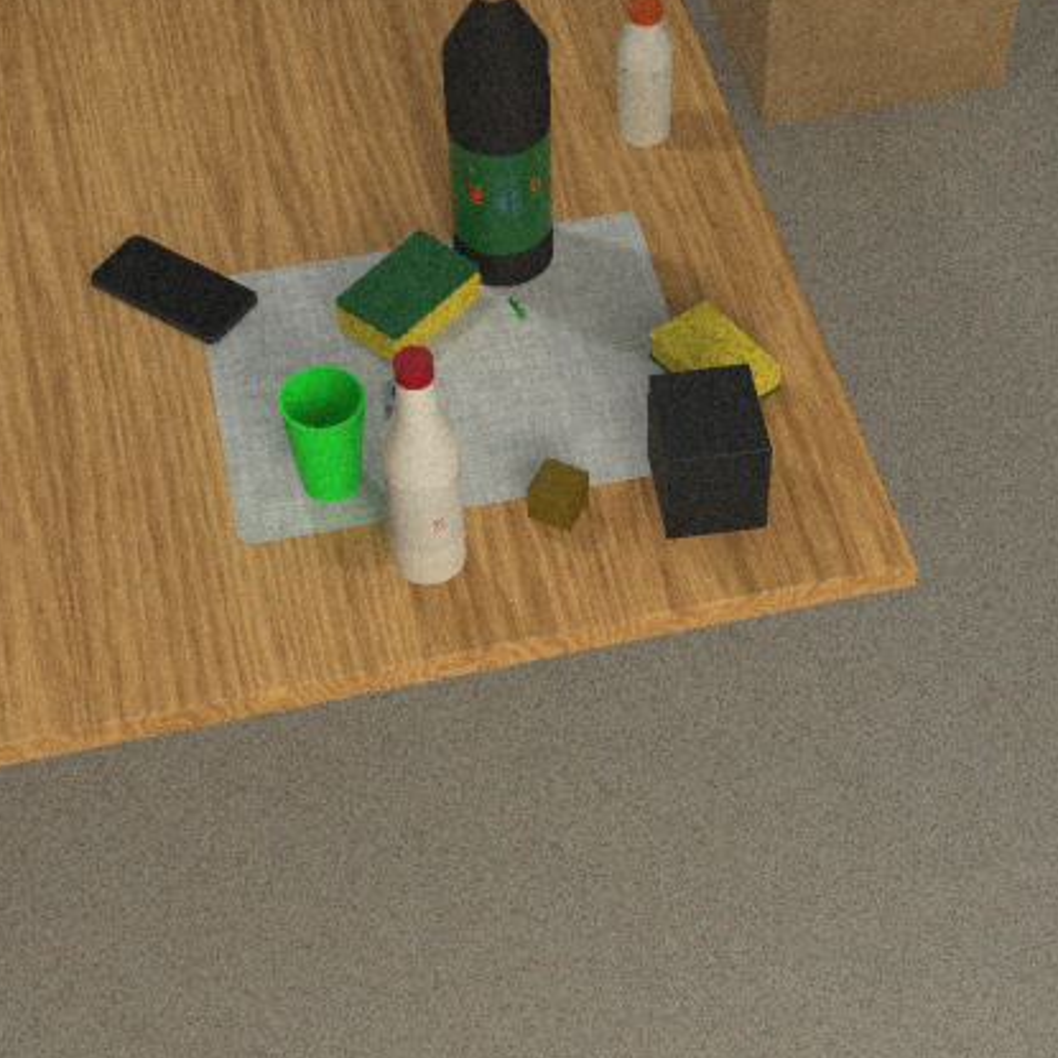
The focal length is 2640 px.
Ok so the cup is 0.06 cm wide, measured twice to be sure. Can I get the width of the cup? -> It looks closer to 0.06 m, so I'd double-check that 0.06 cm.
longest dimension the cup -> Around 0.11 m.
